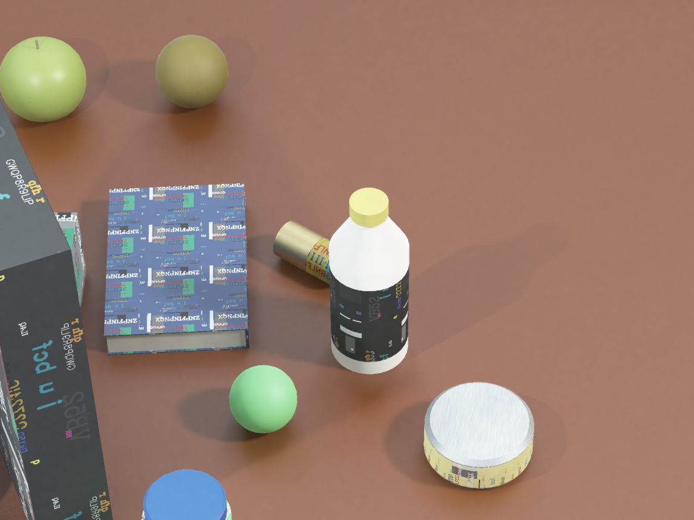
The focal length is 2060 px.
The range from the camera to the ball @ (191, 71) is 1.85 m.
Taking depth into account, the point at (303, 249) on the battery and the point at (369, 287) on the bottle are 0.15 m apart.
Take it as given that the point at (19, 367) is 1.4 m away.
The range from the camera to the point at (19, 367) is 1.4 m.
